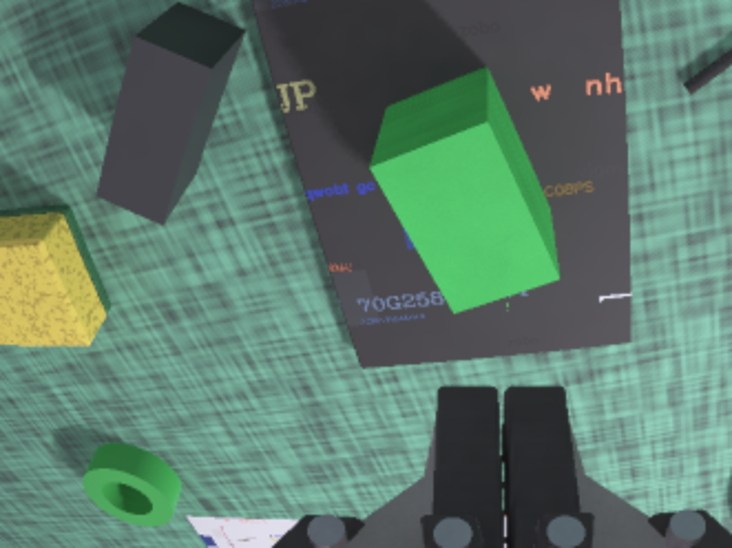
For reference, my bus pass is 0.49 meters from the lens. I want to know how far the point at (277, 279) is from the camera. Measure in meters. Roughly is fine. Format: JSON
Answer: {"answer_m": 0.3}
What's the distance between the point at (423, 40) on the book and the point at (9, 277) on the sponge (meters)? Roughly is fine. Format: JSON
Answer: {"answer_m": 0.2}
